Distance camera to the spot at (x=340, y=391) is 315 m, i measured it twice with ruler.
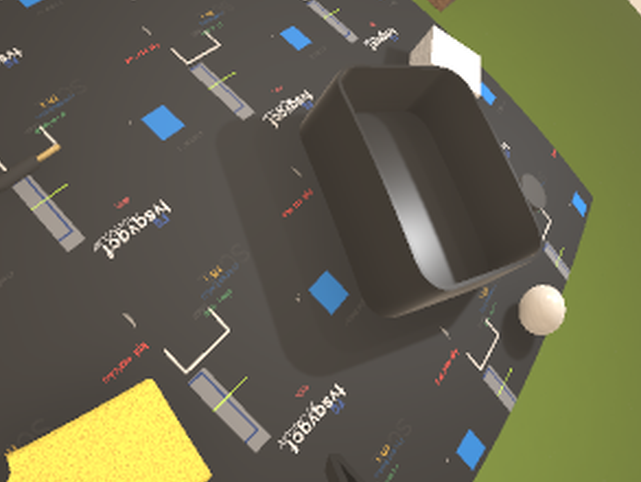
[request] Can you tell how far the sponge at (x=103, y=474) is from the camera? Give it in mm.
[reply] 207 millimetres.
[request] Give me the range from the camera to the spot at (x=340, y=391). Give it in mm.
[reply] 315 m can't be right. It looks like about 315 millimetres.
